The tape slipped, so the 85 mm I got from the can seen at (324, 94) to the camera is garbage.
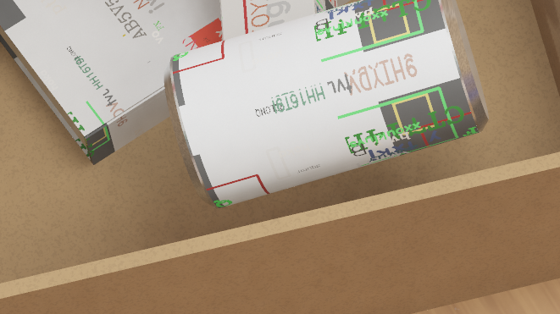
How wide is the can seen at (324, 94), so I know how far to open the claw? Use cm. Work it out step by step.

Depth ≈ 113.1 cm
Endpoints: (301, 18), (346, 170)
Size in the image = √((346 - 301)² + (170 - 18)²) = 159 px
Focal length ≈ 2770 px
Physical size = depth × size in the image / focal length = 113.1 × 159 / 2770 = 6.5 cm
